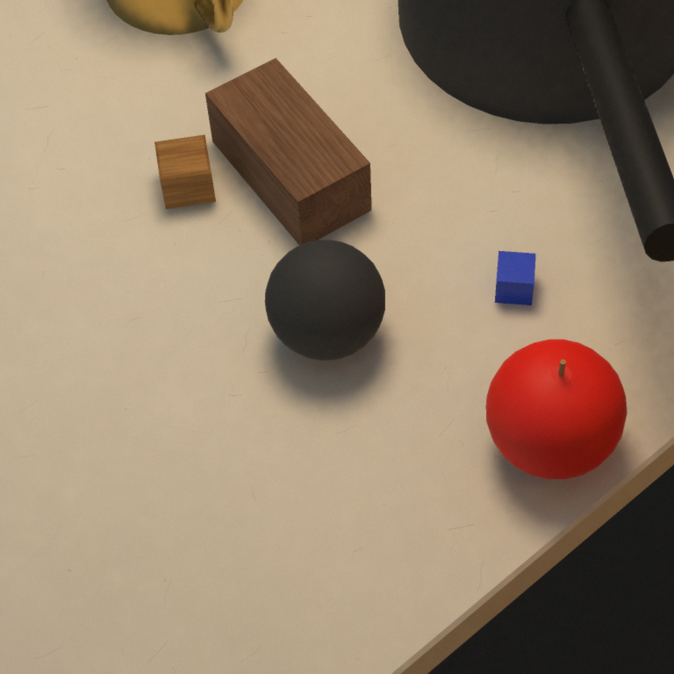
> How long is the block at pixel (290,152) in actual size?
9.5 cm
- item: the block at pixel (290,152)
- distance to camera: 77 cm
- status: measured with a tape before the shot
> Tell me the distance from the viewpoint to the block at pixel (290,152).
77 cm
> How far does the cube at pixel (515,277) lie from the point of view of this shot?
75.5 cm
